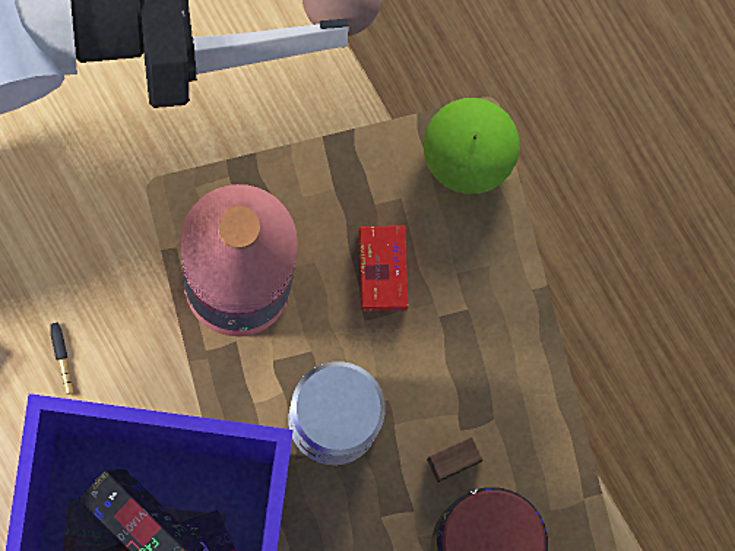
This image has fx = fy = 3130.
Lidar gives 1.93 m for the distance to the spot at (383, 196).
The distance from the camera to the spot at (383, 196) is 1.93 m.
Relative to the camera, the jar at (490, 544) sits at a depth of 1.83 m.
